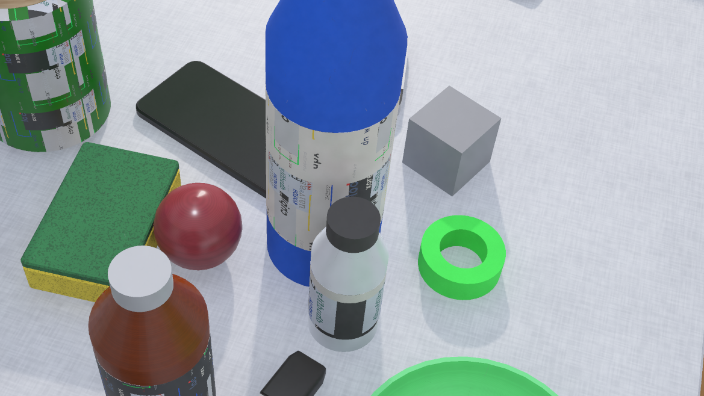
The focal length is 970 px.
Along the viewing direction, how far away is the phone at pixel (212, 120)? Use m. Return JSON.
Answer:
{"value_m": 0.716}
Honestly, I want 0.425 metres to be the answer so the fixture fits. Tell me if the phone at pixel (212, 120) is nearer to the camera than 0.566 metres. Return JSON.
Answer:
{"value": false}
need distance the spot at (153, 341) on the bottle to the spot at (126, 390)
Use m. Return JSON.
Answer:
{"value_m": 0.04}
